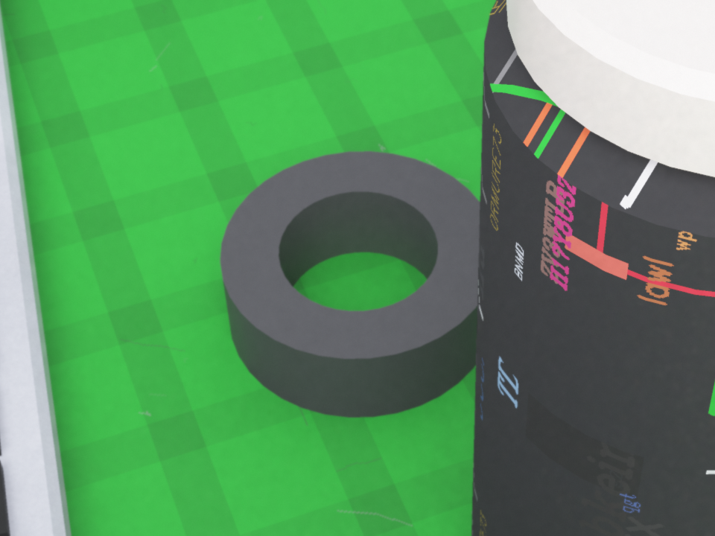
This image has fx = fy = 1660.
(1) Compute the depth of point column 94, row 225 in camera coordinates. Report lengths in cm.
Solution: 36.5 cm
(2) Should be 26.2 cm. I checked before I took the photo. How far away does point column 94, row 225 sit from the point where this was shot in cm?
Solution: 26.2 cm
